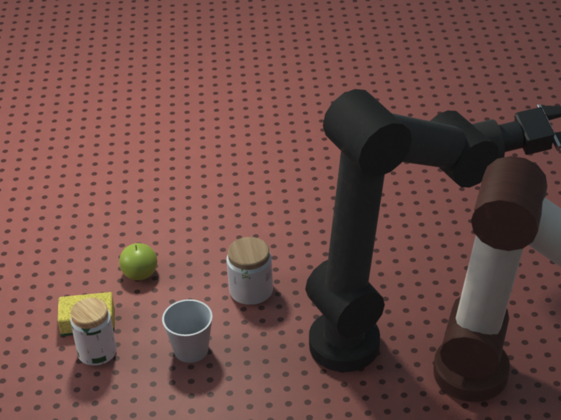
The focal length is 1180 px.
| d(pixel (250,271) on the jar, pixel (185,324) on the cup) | 0.15 m |
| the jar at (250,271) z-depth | 2.1 m |
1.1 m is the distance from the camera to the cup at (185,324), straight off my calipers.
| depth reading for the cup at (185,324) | 1.1 m |
